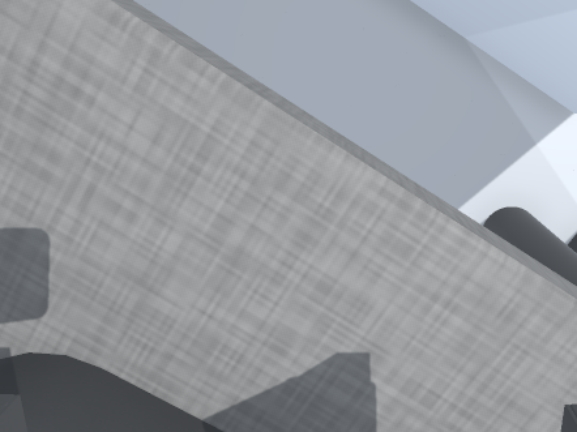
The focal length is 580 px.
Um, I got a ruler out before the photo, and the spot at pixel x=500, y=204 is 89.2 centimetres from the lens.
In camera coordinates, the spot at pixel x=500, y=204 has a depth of 89.2 centimetres.
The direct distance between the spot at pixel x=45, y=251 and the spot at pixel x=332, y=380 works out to 8.3 centimetres.
